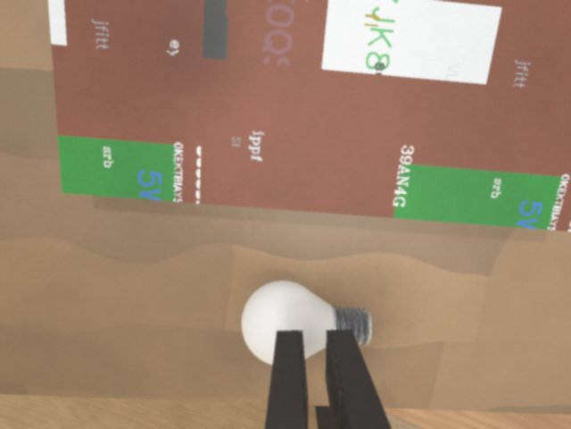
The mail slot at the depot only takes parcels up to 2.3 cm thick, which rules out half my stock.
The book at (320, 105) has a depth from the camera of 13.6 cm.
